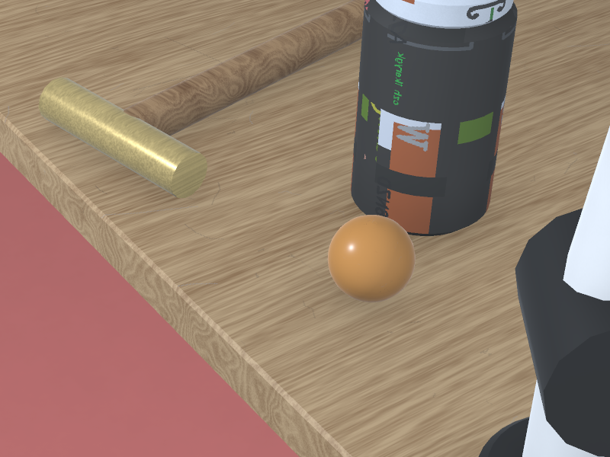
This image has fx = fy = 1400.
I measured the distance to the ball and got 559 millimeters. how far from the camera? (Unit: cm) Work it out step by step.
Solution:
Distance from the camera = 55.9 cm, as given
So the depth is 55.9 cm.
